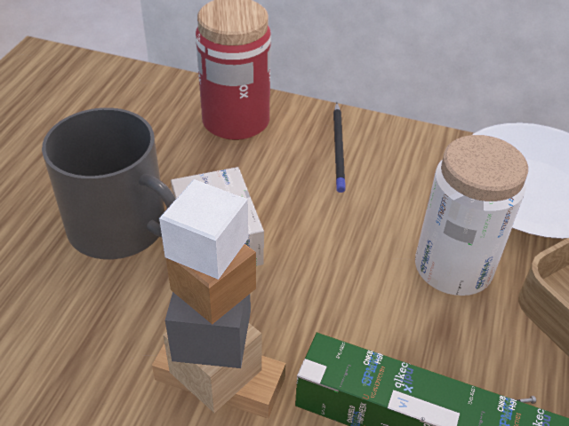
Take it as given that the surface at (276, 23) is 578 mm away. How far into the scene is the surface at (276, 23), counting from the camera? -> 578 mm.
